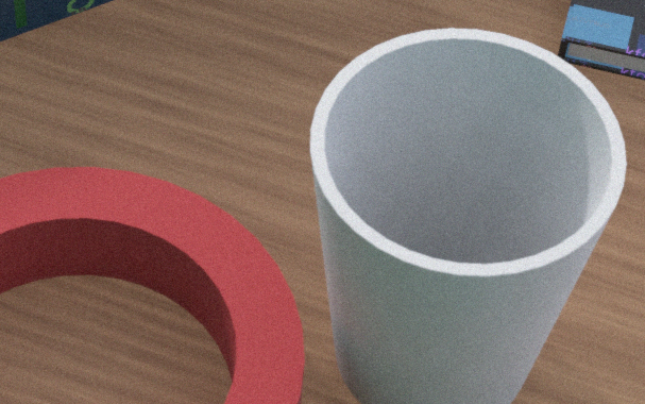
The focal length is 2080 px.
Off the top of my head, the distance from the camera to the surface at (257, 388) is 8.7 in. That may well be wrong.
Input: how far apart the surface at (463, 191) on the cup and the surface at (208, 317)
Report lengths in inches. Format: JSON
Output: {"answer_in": 2.7}
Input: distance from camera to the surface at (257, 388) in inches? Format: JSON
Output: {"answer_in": 18.7}
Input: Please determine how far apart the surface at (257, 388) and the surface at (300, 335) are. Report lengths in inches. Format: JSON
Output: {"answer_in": 0.7}
